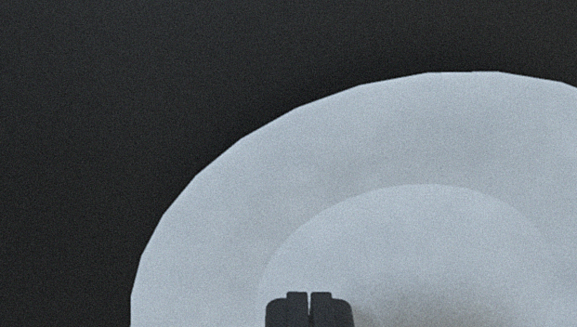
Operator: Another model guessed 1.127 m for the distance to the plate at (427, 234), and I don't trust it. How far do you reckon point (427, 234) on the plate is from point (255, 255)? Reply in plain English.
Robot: A string stretched from point (427, 234) on the plate to point (255, 255) would measure 0.074 m.
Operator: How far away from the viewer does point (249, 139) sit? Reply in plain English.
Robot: The distance between the lens and point (249, 139) is 0.143 m.
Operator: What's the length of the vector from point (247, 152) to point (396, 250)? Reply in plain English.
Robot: Point (247, 152) and point (396, 250) are 0.085 m apart.
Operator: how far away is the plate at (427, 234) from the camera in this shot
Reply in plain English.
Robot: The range from the camera to the plate at (427, 234) is 0.187 m.
